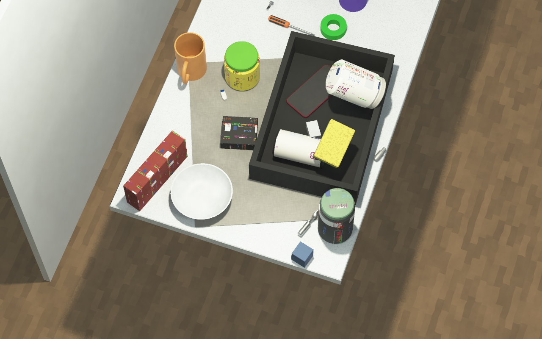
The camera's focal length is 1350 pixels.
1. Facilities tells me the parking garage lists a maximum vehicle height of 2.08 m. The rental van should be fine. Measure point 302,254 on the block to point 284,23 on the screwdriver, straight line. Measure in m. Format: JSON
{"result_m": 0.64}
